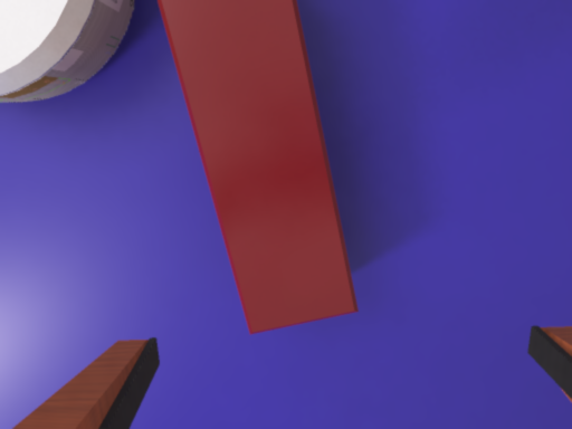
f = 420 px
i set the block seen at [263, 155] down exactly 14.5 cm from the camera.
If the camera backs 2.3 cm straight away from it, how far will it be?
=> 16.8 cm.
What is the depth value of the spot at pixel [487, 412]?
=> ~21.6 cm.
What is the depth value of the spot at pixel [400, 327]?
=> ~20.3 cm.
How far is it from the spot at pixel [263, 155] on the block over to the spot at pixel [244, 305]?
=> ~5.8 cm.
